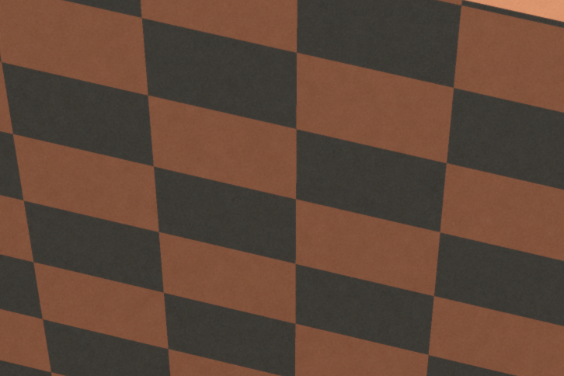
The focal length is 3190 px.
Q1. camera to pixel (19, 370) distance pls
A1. 36.8 in.

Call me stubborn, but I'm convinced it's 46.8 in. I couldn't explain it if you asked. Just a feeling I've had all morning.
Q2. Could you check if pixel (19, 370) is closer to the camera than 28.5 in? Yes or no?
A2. No.

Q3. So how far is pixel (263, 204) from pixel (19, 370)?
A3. 6.4 in.

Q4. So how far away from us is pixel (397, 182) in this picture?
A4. 30.3 in.

